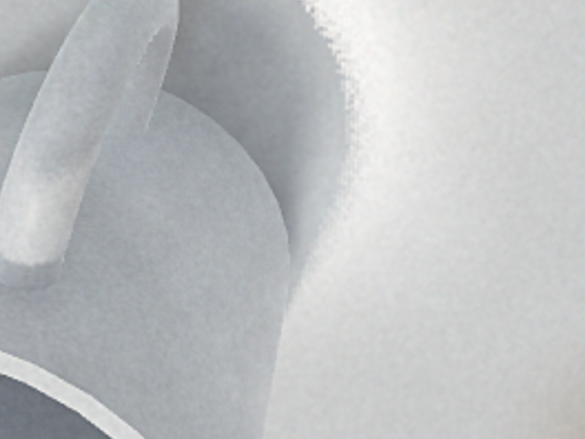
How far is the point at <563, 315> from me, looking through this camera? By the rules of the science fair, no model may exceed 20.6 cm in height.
Its depth is about 21.9 cm.
